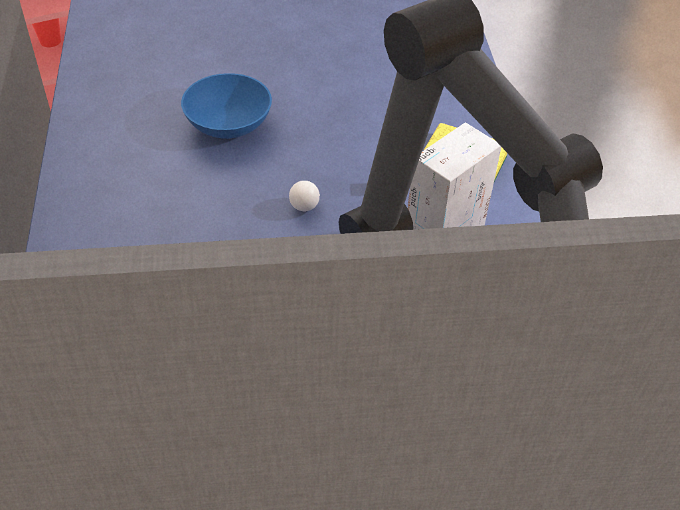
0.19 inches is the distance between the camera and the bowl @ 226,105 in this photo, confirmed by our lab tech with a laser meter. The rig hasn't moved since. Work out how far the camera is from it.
Roughly 54 inches. The 0.19 inches figure must have the wrong number or unit.
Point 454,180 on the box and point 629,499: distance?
approx. 16.7 inches
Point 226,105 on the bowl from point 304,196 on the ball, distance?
approx. 10.5 inches
